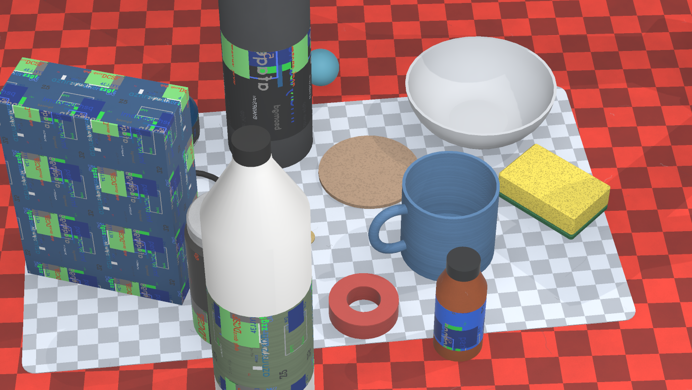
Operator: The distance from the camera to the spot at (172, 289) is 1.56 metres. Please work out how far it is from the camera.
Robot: That's 1.56 metres.
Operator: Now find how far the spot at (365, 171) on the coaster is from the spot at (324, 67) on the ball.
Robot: I get 0.14 metres.
